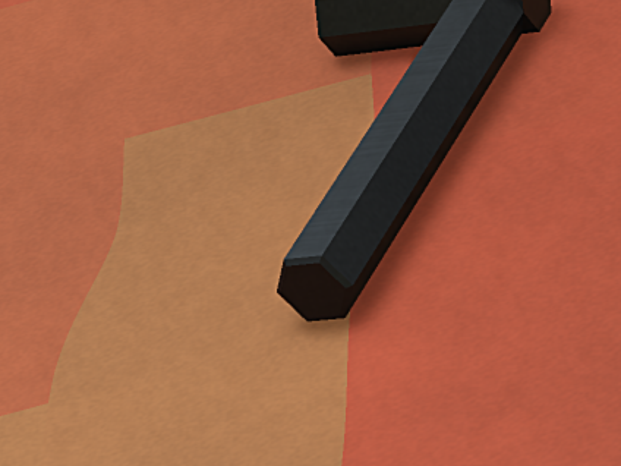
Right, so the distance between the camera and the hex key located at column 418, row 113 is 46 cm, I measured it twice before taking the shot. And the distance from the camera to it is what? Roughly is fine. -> 46 cm.
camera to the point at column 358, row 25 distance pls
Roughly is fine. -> 49 cm.
